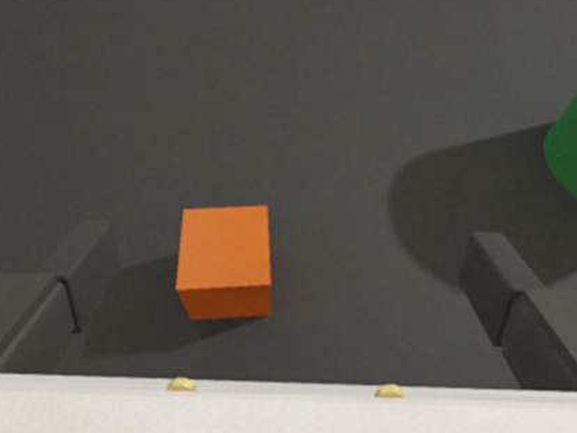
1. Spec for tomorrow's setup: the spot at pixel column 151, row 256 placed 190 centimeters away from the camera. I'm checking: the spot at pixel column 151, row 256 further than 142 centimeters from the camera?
no
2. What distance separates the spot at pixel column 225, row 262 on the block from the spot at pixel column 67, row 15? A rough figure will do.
26 centimeters
